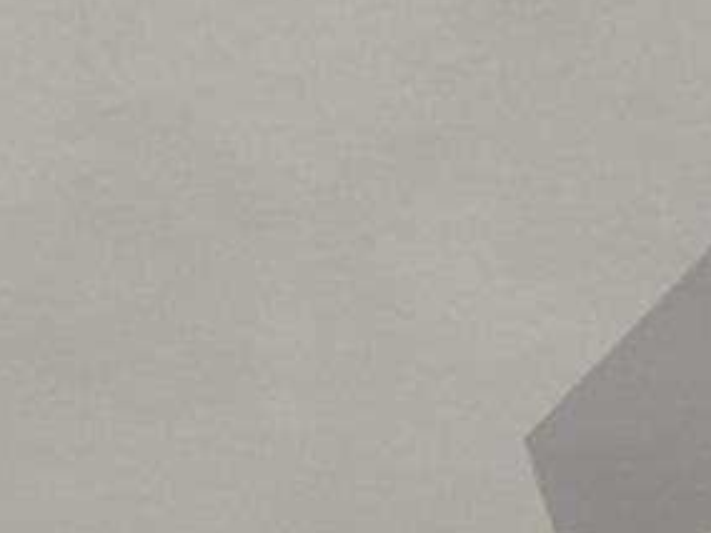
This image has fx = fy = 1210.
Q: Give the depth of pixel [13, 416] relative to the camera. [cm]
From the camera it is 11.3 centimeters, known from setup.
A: 11.3
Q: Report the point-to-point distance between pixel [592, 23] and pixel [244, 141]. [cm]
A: 2.9
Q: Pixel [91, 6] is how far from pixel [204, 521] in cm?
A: 5.1
